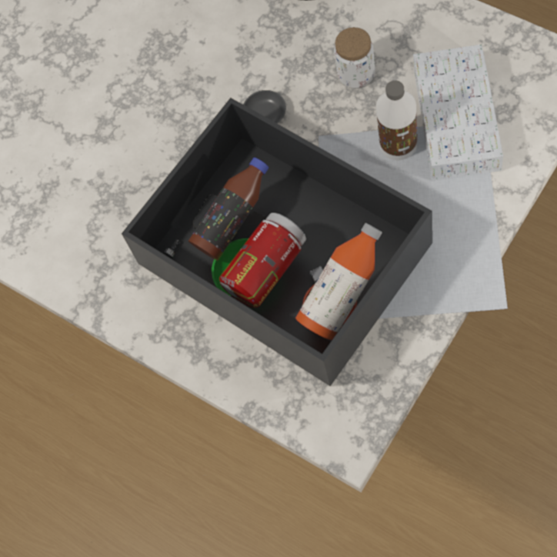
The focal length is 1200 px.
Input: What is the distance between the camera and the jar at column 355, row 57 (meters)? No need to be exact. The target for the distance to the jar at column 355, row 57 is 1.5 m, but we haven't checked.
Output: The camera is 2 m from the jar at column 355, row 57.
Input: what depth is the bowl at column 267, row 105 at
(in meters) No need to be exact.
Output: 2.1 m, roughly.
